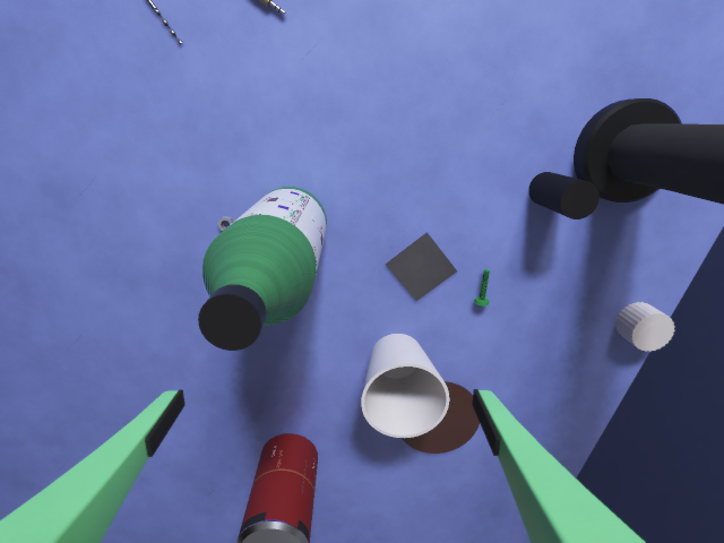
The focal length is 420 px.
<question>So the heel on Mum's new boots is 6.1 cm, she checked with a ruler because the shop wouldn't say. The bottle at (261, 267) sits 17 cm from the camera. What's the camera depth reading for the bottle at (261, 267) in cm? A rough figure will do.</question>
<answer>The depth of the bottle at (261, 267) is 17 cm.</answer>
